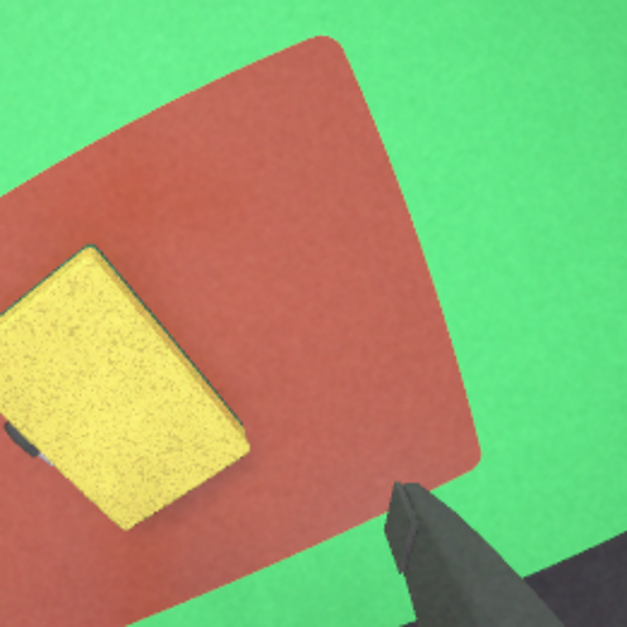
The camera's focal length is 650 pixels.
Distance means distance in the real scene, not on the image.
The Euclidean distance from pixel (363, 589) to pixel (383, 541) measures 3.9cm.
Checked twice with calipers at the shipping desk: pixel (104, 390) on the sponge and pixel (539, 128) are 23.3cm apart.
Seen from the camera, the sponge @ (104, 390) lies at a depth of 25.8cm.
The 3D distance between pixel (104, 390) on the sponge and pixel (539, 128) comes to 23.3cm.
